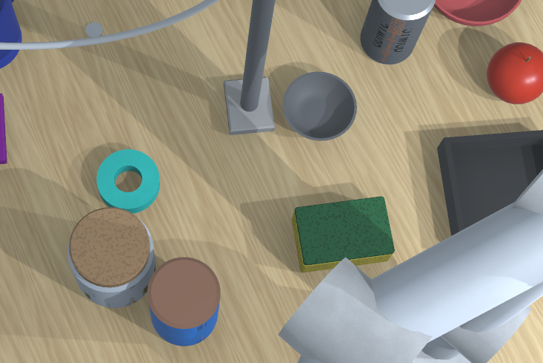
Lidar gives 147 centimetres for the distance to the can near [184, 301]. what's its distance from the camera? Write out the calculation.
Depth = 147.0 cm (from the question)
So the depth is 147.0 cm.
